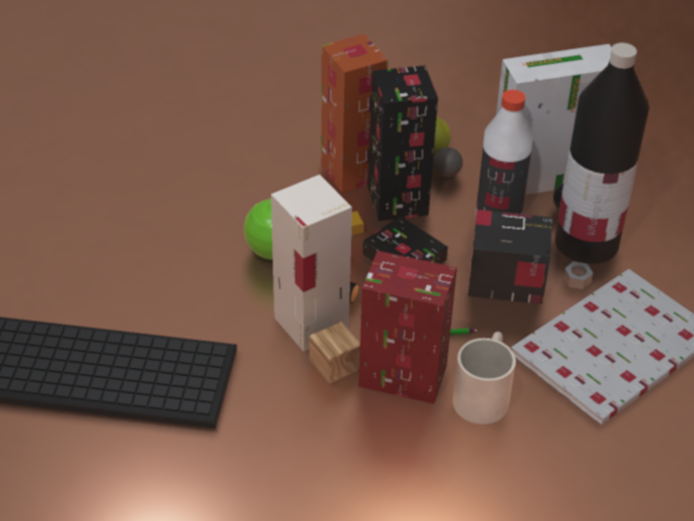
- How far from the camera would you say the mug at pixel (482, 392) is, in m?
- 1.59 m
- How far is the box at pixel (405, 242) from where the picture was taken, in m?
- 1.82 m
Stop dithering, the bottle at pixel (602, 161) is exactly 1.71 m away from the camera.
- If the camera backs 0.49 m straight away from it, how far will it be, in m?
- 2.2 m
